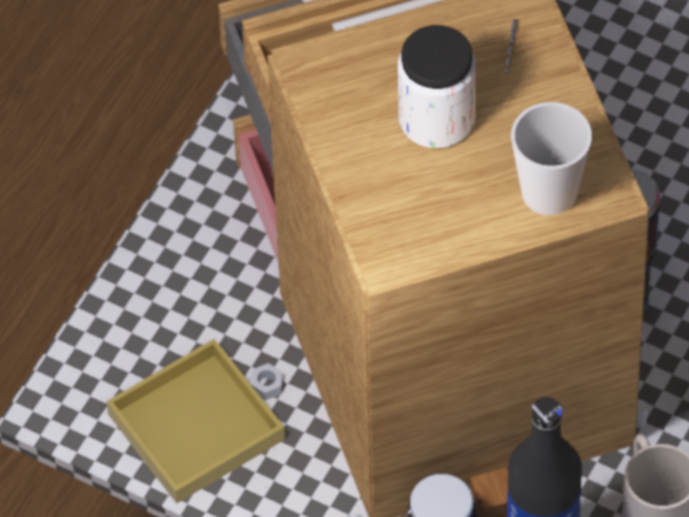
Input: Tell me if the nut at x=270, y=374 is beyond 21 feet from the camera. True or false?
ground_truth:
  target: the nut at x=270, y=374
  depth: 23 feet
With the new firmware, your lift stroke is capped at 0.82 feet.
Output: True
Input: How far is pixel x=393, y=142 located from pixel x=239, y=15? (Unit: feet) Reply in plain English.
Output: The 3D distance between pixel x=393, y=142 and pixel x=239, y=15 comes to 1.7 feet.
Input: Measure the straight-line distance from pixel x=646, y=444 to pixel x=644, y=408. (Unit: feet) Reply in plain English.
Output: The distance from pixel x=646, y=444 to pixel x=644, y=408 is 0.4 feet.
